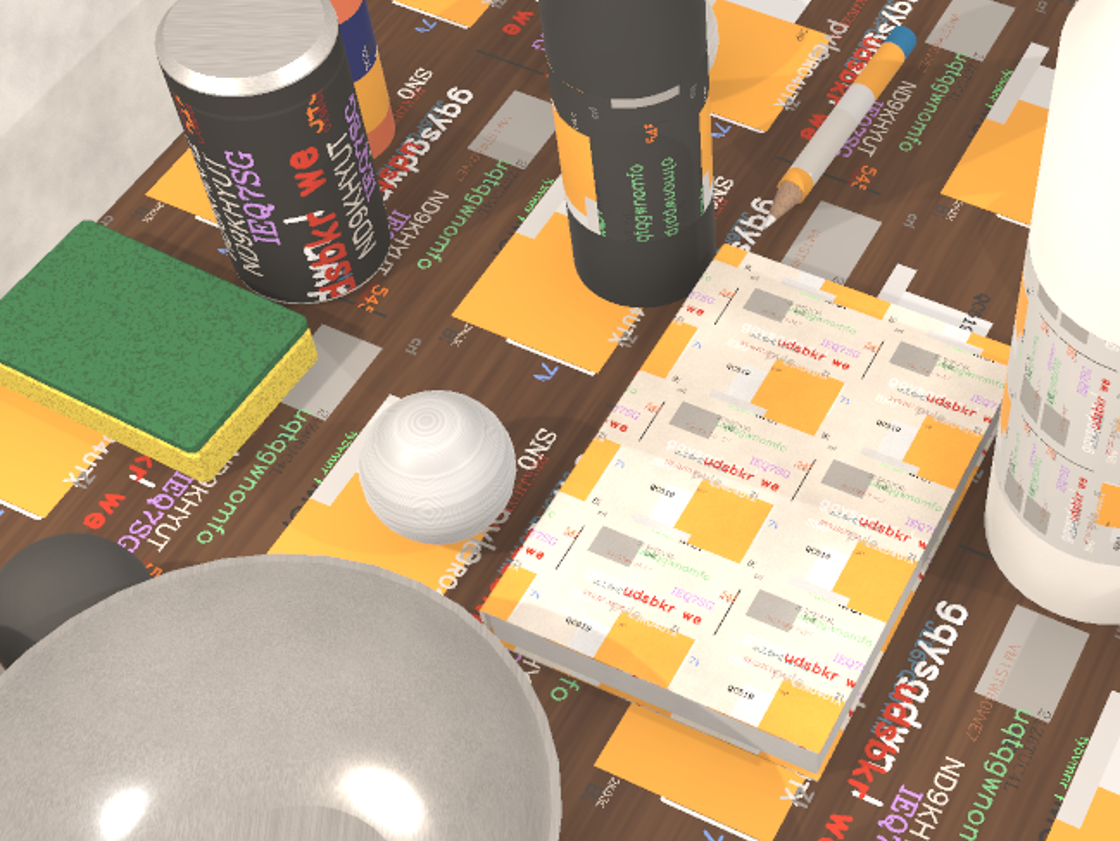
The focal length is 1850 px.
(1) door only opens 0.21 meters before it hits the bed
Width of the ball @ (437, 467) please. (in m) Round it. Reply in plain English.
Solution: 0.05 meters
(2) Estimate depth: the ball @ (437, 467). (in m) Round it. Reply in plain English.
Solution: Maybe 0.65 meters.
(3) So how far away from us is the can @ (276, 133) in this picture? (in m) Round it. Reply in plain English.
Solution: 0.68 meters, roughly.
